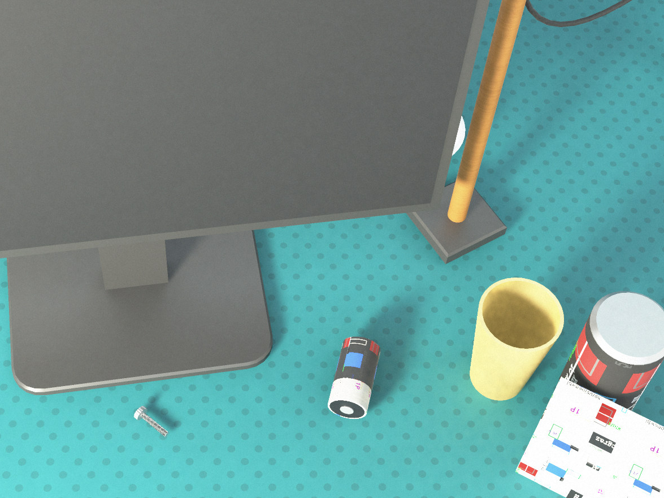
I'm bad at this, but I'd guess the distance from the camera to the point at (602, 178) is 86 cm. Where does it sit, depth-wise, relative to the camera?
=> In camera coordinates, the point at (602, 178) has a depth of 117.1 cm.
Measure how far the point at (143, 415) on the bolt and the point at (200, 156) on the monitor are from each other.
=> The Euclidean distance from the point at (143, 415) on the bolt to the point at (200, 156) on the monitor measures 23 cm.
